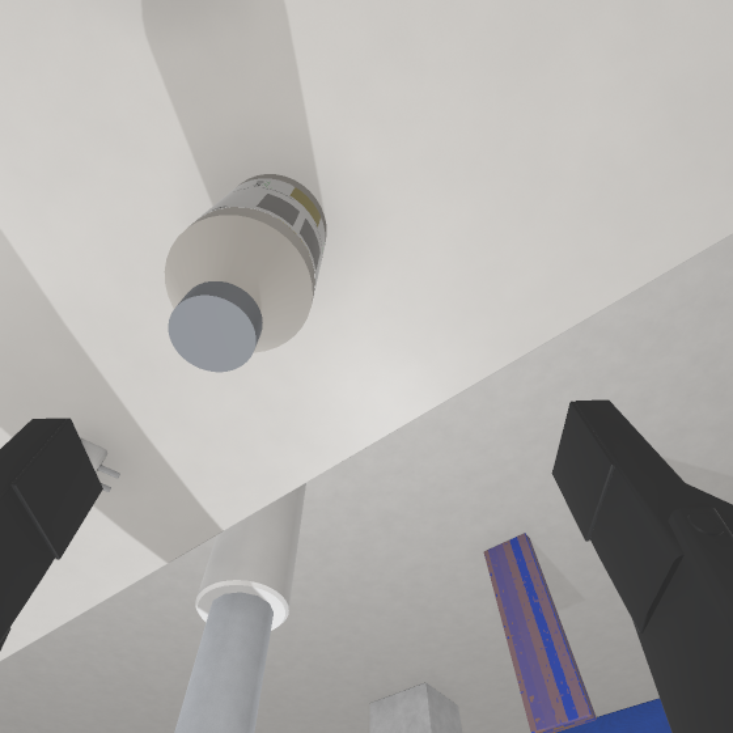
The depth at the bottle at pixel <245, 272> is 0.172 metres.
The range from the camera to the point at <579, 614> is 1.993 metres.
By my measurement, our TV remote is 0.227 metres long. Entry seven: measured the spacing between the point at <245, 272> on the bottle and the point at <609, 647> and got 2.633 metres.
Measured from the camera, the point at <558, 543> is 1.75 metres away.
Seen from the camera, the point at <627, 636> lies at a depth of 2.088 metres.
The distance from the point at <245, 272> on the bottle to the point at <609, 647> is 2.633 metres.
